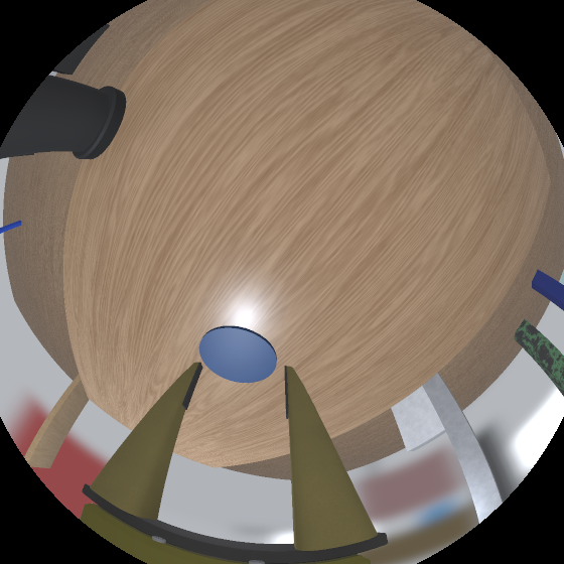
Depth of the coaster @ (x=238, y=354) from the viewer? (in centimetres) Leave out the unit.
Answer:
20.3
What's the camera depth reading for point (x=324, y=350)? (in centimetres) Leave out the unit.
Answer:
20.4
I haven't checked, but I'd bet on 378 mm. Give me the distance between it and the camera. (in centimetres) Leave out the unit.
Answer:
20.4
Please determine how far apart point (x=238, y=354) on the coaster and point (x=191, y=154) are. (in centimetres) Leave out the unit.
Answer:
20.4
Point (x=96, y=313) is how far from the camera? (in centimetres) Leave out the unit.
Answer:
19.8
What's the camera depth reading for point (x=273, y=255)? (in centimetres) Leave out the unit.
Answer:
16.2
